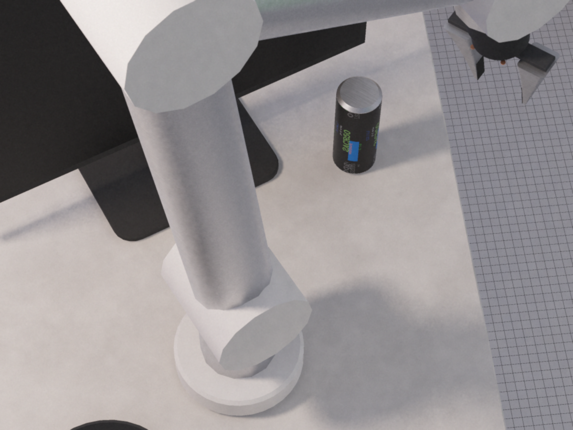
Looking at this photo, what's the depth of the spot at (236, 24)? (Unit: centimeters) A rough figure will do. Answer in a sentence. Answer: That's 92 cm.
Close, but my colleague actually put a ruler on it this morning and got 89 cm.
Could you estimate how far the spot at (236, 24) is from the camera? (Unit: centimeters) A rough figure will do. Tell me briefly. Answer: Depth: 89 cm.
